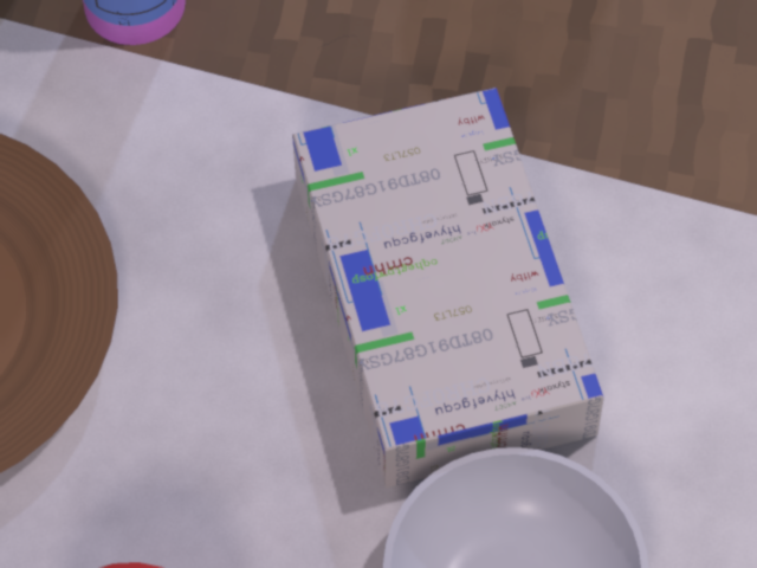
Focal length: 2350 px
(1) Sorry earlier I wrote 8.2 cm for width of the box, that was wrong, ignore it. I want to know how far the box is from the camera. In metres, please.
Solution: 0.987
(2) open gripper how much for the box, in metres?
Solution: 0.096
